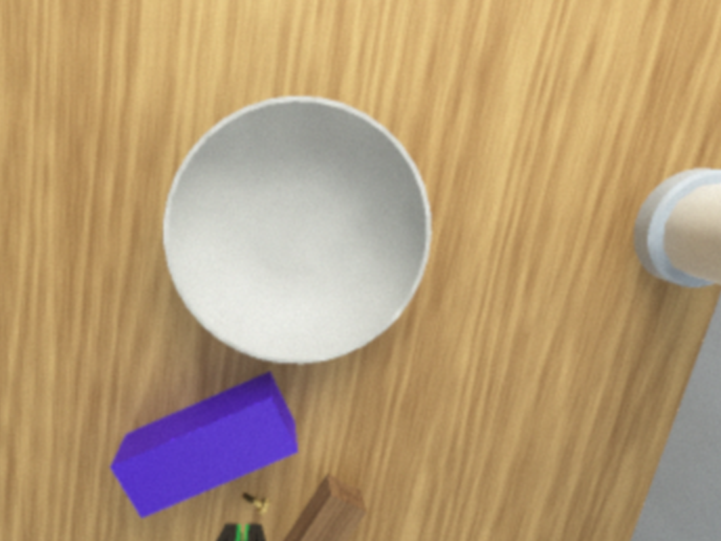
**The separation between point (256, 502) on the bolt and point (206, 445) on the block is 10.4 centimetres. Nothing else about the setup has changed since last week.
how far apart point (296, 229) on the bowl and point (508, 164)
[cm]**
In the real scene, point (296, 229) on the bowl and point (508, 164) are separated by 18.2 cm, point to point.

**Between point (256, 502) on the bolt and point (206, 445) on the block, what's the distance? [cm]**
Measured in 3D, the distance from point (256, 502) on the bolt to point (206, 445) on the block is 10.4 cm.

